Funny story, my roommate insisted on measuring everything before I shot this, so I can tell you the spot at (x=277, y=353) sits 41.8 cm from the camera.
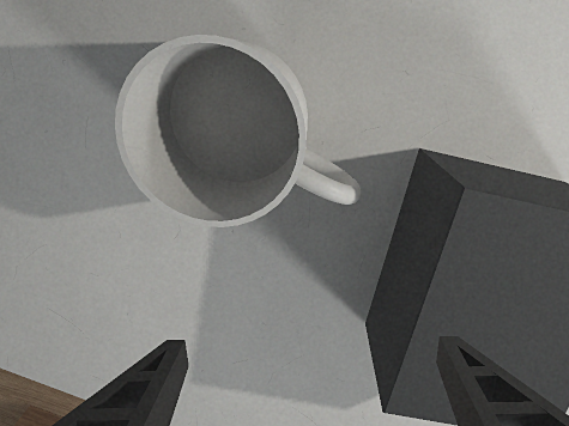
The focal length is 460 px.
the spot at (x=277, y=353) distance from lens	41.8 cm
